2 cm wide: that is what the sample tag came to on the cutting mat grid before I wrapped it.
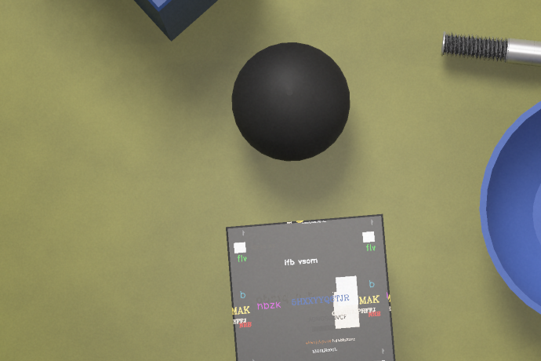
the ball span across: 5 cm
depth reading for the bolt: 102 cm
